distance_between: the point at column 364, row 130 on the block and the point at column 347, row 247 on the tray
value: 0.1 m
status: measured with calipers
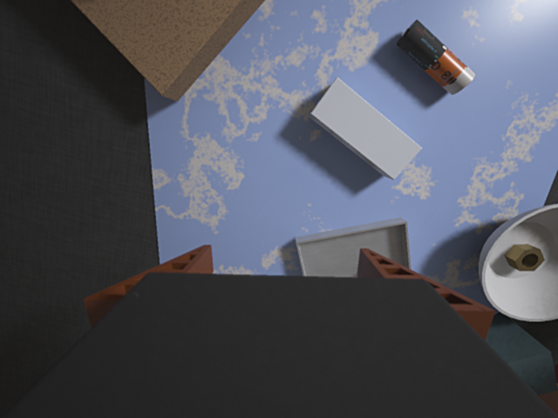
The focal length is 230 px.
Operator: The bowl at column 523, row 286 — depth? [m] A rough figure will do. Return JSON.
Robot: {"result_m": 0.21}
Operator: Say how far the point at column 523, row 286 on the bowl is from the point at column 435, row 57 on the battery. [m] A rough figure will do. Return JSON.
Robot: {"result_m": 0.21}
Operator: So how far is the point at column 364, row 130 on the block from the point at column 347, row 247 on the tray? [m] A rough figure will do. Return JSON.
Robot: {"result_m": 0.1}
